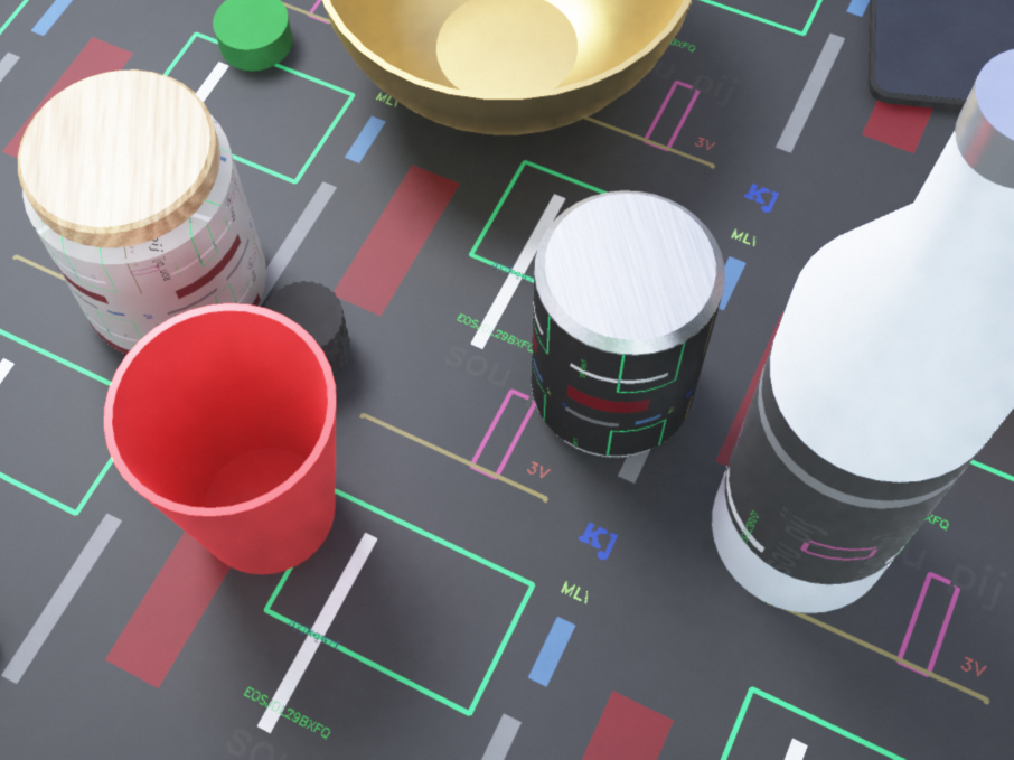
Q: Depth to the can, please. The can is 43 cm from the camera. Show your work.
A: Distance ≈ 43.0 cm, as given
Answer: 43.0 cm
